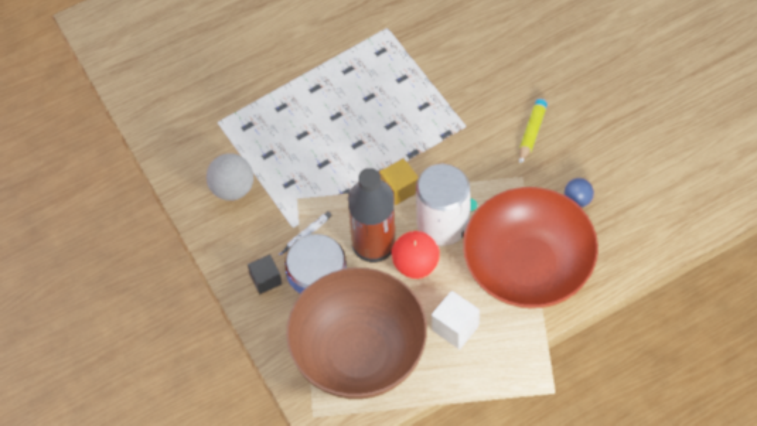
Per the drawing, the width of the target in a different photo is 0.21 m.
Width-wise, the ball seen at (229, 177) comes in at 0.06 m.
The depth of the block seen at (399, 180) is 2.65 m.
